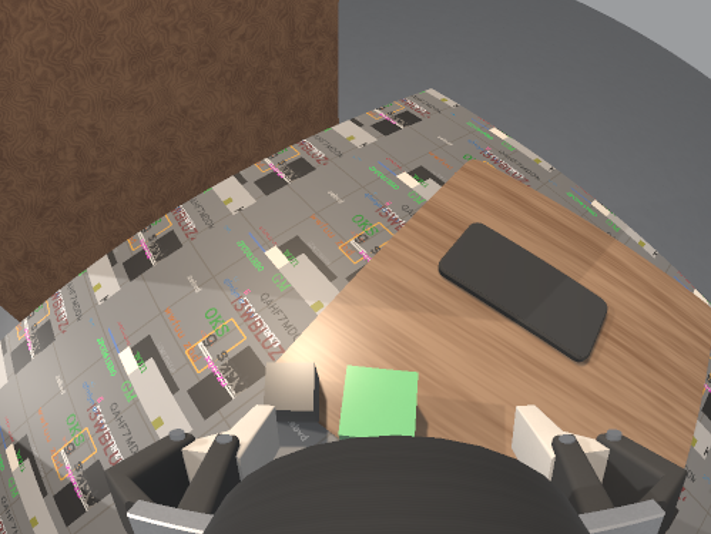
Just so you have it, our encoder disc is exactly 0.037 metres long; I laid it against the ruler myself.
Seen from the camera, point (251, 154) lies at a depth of 0.673 metres.
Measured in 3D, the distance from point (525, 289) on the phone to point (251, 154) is 0.54 metres.
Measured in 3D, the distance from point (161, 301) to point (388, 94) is 1.616 metres.
